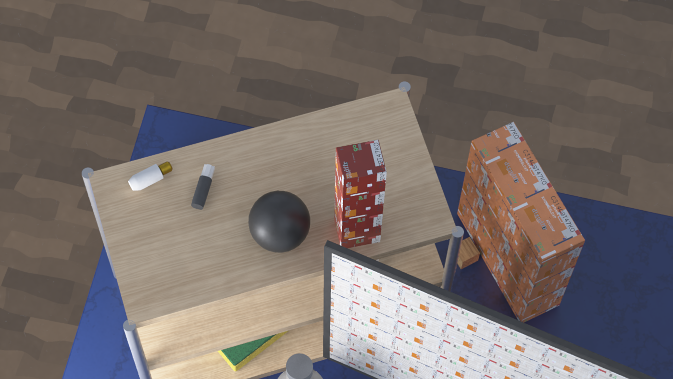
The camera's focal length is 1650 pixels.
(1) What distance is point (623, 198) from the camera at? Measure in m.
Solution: about 3.13 m
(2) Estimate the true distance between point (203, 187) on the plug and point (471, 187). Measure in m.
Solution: about 0.39 m
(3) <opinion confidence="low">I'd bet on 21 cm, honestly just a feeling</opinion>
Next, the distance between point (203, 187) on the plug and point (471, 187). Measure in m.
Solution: about 0.39 m
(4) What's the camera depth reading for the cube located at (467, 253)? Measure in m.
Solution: about 2.1 m
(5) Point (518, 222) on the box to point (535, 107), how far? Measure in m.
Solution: about 1.32 m
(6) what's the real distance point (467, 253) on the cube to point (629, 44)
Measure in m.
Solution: about 1.29 m
